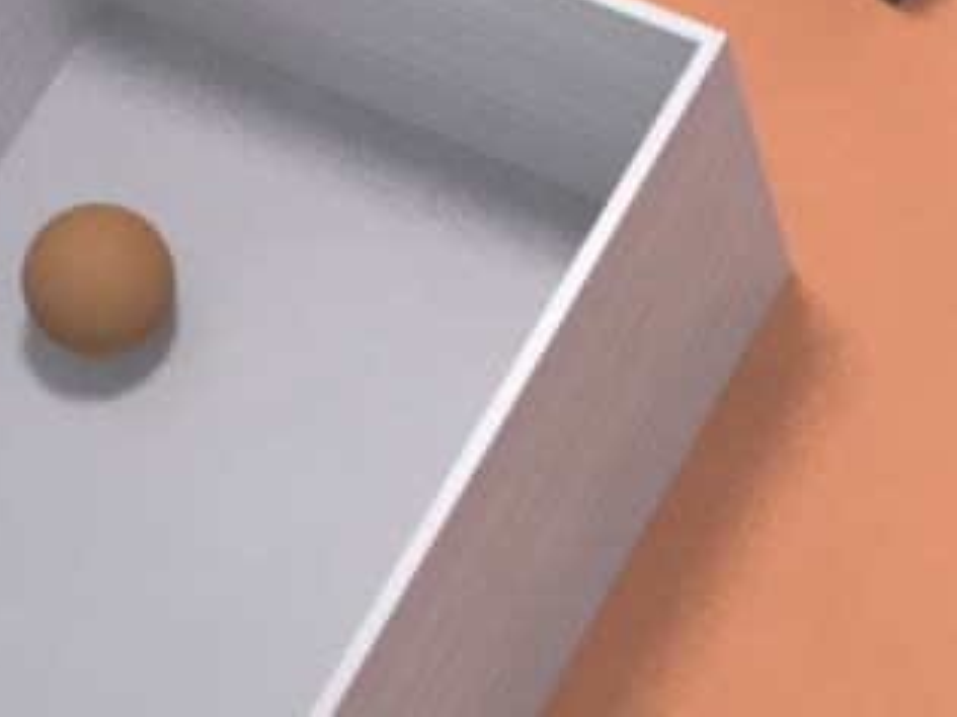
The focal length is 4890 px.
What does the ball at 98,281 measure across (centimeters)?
6 cm
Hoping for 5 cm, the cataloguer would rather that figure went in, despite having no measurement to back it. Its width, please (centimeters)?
6 cm
